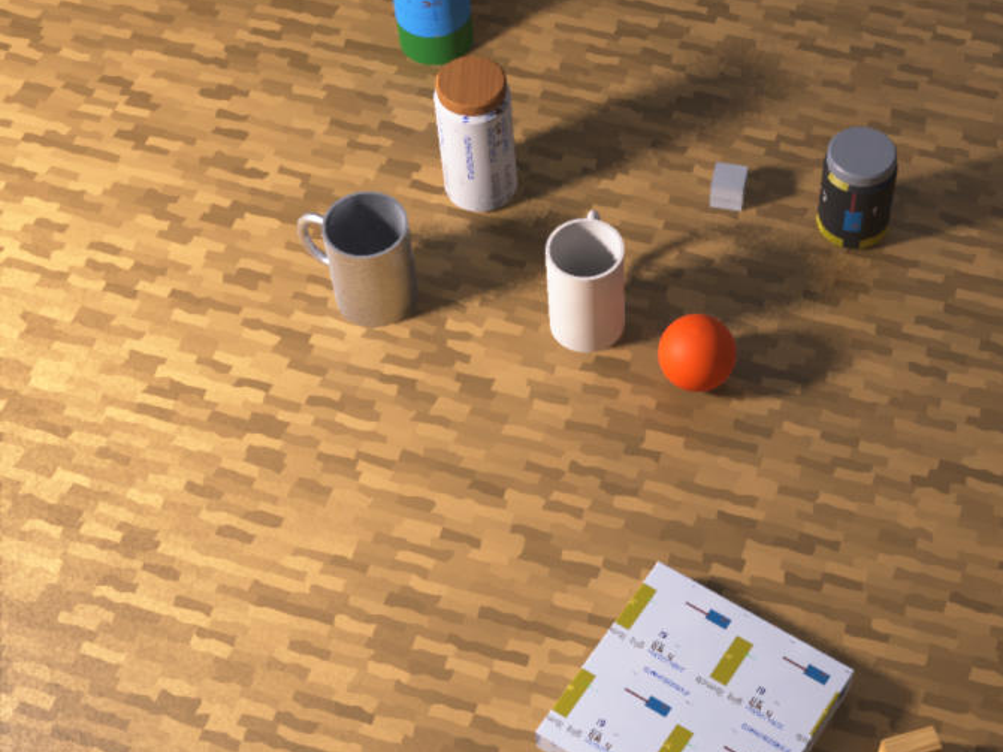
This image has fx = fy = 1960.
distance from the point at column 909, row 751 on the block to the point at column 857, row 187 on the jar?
It comes to 1.7 feet.

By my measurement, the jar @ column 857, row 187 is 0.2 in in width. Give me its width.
0.2 in can't be right. It looks like about 0.2 feet.

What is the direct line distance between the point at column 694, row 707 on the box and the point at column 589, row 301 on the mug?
They're about 1.2 feet apart.

